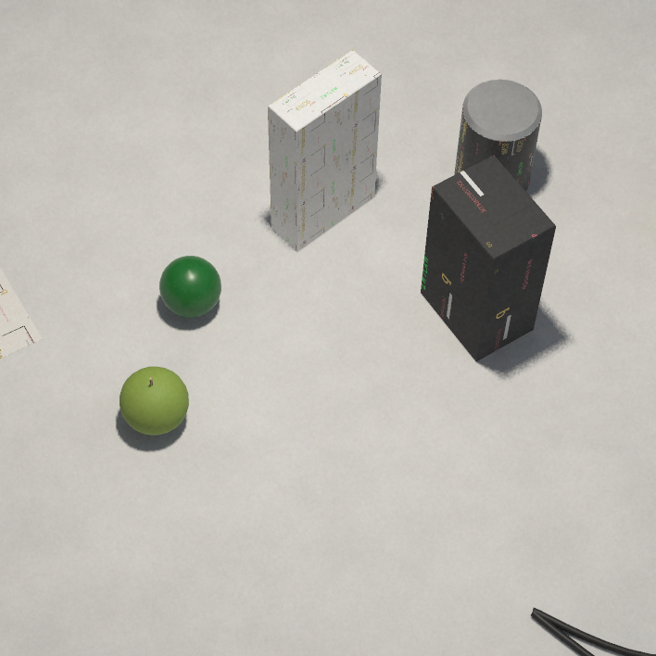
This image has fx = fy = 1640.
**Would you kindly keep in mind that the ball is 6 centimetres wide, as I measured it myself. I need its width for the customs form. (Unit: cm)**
6 centimetres

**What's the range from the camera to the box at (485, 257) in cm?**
150 centimetres

